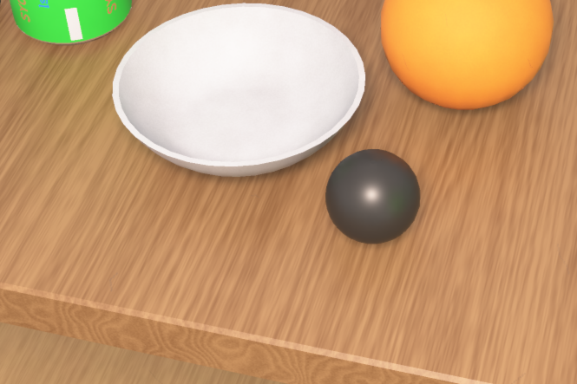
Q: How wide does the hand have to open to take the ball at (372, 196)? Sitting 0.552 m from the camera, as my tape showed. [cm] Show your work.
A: Distance ≈ 55.2 cm (as stated)
Edges: (325, 196), (419, 196)
Span in the image = 419 - 325 = 94 px
Focal length ≈ 1250 px
Physical span = distance × span in the image / focal length = 55.2 × 94 / 1250 = 4.2 cm
